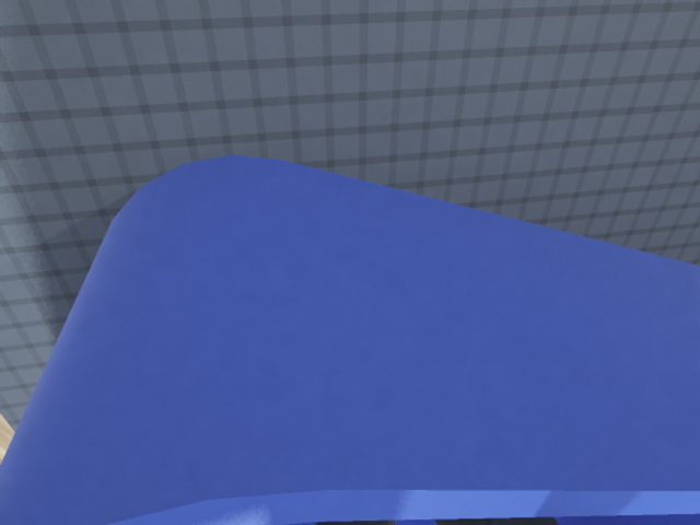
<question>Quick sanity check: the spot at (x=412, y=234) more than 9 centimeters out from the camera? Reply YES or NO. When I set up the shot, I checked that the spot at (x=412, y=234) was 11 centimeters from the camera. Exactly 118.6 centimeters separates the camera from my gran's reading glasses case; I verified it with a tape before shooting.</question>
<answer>YES</answer>
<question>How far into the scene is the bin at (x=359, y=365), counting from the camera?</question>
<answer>around 6.7 centimeters</answer>
